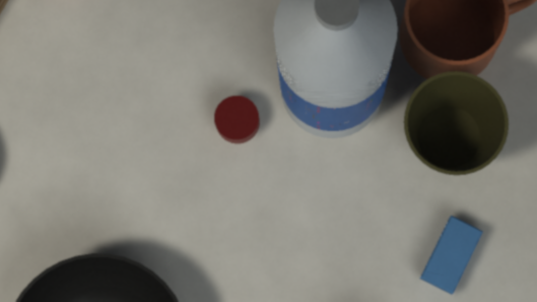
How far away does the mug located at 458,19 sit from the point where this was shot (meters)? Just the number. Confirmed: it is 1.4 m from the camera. 1.4
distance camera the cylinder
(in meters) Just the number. 1.36
